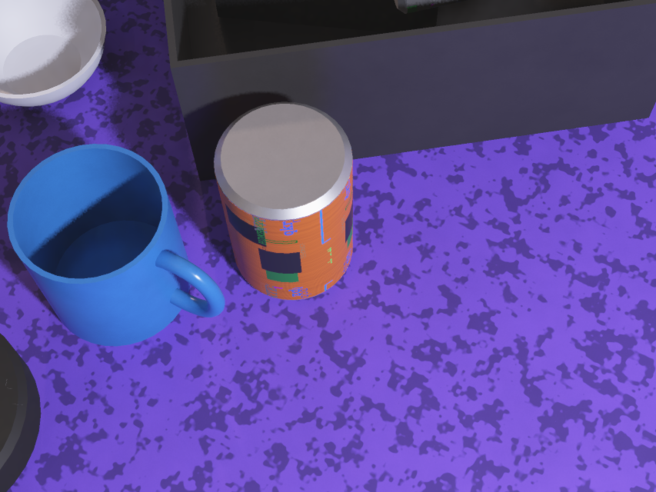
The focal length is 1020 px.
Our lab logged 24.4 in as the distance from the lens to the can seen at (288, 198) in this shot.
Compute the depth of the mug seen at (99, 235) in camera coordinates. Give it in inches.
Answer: 29.6 in
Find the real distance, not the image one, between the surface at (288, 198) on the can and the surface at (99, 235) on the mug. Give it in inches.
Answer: 7.7 in
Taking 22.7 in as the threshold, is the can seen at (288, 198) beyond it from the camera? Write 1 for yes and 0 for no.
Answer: 1
